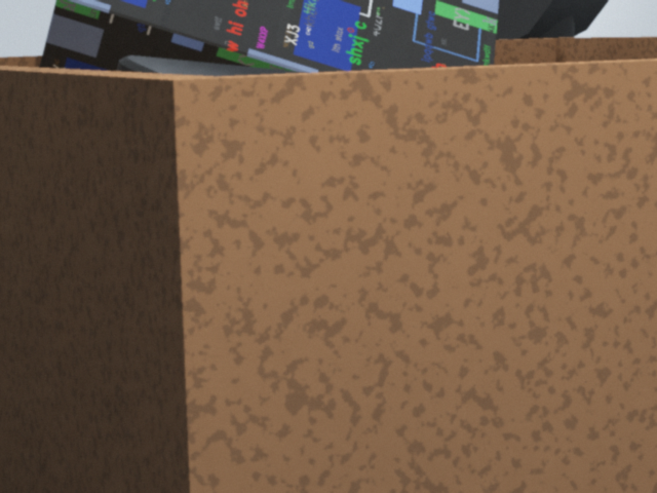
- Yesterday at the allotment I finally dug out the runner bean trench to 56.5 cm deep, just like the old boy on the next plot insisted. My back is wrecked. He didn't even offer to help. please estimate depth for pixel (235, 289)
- Around 29.5 cm
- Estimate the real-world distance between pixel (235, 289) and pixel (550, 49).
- Around 47.8 cm
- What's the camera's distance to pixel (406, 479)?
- Around 31.1 cm
